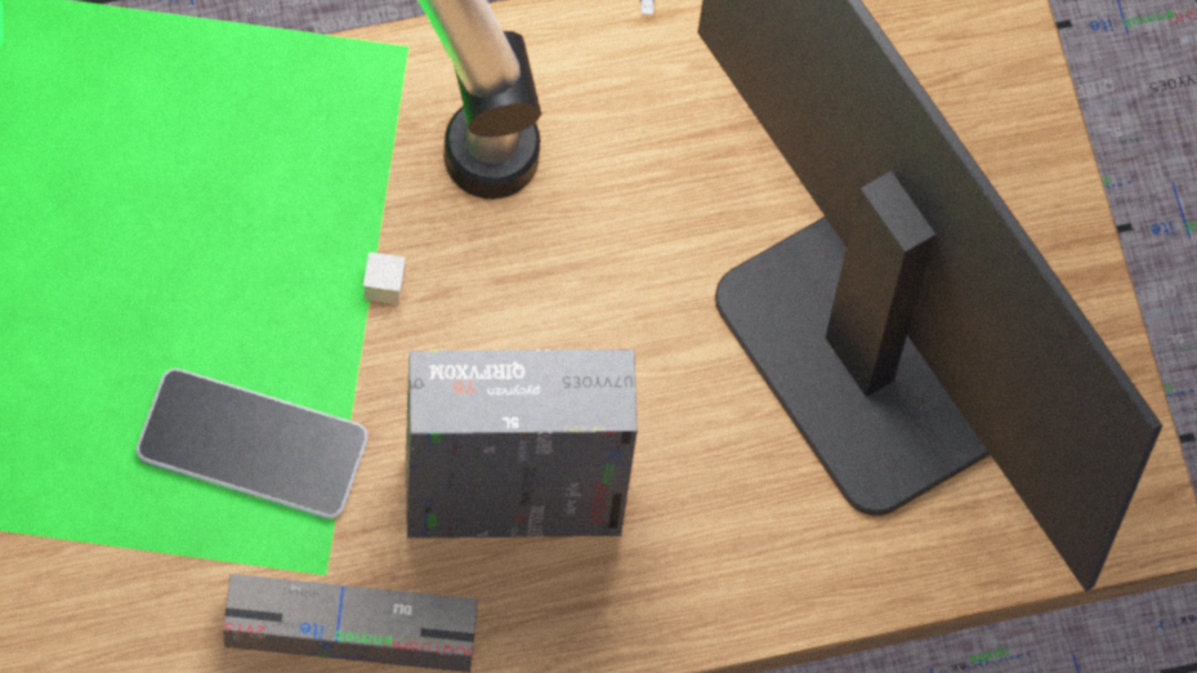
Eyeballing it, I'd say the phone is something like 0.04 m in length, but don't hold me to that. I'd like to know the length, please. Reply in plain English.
The overall length of the phone works out to 0.16 m.
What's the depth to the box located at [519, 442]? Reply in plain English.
The z-distance from the camera to the box located at [519, 442] is 3.43 m.
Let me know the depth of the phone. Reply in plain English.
The depth of the phone is 3.61 m.
